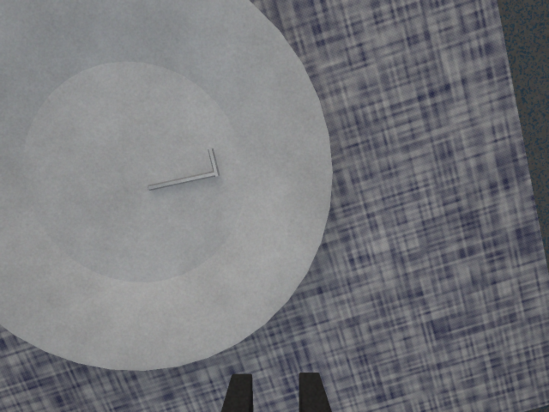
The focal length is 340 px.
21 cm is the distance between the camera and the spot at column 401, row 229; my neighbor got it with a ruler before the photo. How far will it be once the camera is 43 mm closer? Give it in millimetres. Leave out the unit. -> 167
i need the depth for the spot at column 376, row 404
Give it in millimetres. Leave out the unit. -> 230
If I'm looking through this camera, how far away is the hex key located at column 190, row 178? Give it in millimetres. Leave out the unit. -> 196
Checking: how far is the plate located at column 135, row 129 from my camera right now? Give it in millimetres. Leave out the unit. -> 194
